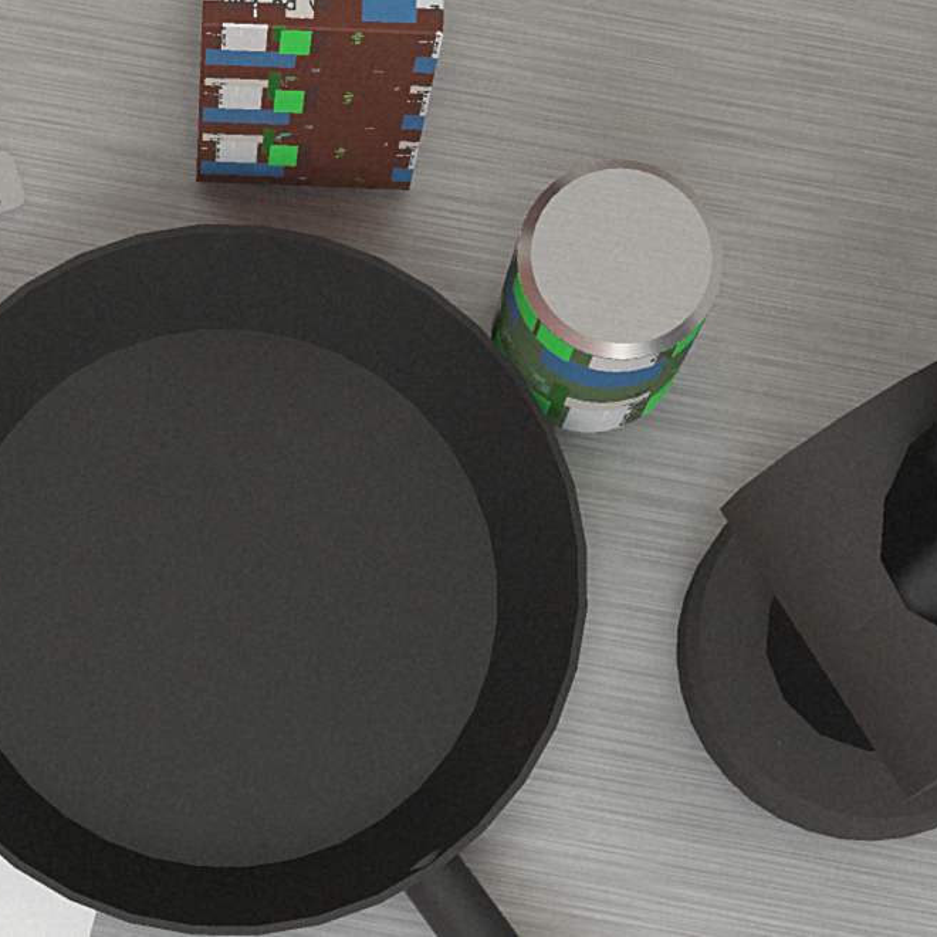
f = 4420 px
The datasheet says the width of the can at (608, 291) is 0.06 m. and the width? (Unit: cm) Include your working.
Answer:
Real size = 6.0 cm (from the question)
No estimate is needed, so the answer is 6.0 cm.
